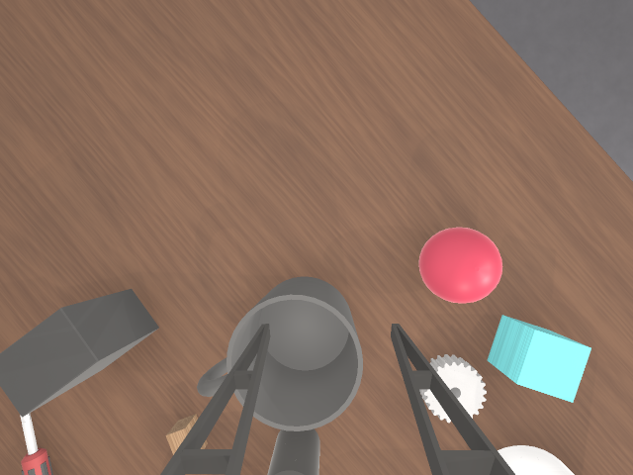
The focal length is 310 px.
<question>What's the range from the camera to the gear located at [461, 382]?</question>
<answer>242 millimeters</answer>
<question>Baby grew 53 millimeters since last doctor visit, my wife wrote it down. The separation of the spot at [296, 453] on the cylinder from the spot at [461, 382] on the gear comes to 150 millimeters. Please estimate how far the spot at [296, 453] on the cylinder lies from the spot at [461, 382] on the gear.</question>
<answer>150 millimeters</answer>
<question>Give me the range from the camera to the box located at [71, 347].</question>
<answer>214 millimeters</answer>
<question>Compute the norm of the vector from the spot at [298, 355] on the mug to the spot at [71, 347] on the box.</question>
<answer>172 millimeters</answer>
